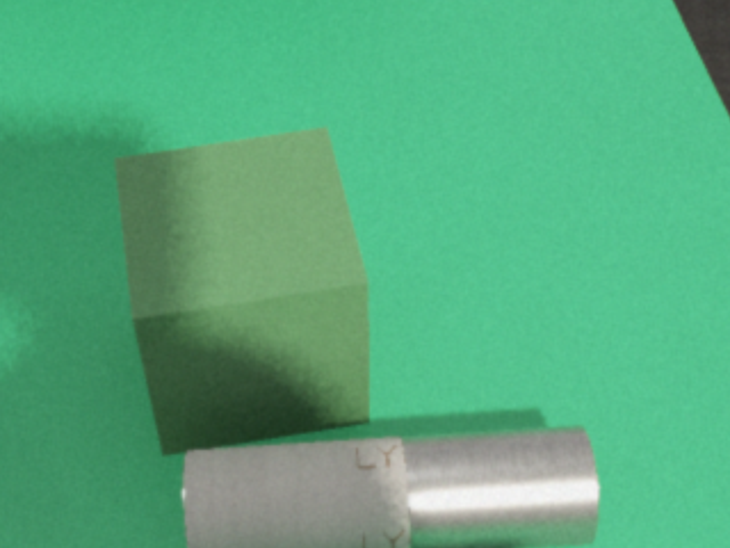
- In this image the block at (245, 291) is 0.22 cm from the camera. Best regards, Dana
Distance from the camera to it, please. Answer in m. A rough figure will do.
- 0.22 cm can't be right. It looks like about 0.22 m.
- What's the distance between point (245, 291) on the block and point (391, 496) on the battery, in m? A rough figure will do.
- ~0.04 m
